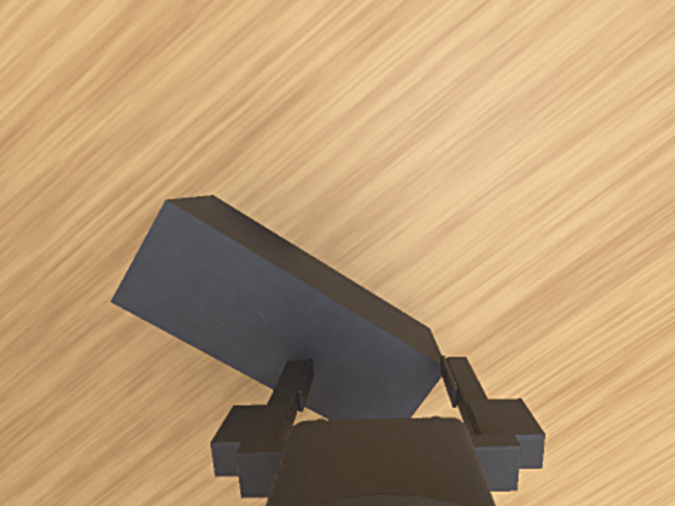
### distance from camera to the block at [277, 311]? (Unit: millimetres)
166 mm

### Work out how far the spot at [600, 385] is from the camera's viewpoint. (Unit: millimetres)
211 mm

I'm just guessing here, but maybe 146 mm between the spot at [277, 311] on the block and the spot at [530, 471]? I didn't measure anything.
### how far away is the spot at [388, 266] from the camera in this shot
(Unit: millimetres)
206 mm

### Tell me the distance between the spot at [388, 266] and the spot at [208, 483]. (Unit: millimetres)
197 mm

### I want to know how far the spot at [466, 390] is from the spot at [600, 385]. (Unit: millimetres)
153 mm

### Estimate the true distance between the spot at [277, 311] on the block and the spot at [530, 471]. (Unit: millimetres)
218 mm

